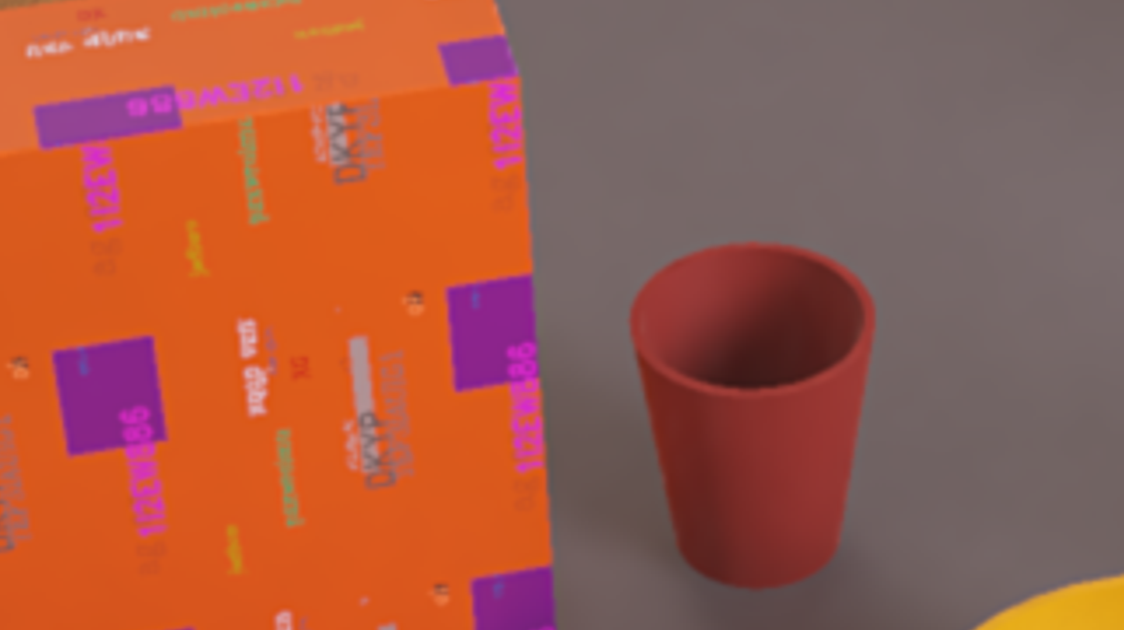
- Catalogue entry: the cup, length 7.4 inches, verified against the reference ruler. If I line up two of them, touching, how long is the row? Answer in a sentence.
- That would be 14.8 inches.
